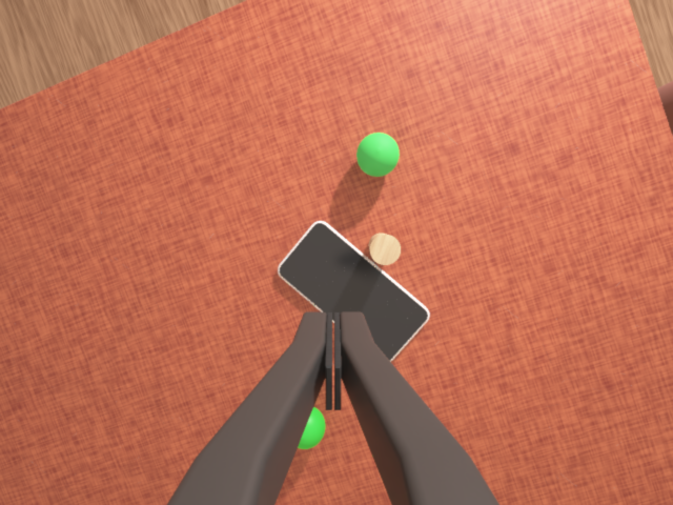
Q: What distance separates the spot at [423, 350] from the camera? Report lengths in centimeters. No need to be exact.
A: 37
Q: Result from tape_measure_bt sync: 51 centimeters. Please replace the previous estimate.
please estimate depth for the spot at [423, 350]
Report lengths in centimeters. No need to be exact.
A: 51
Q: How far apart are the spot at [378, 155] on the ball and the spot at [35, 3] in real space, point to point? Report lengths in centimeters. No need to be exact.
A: 224
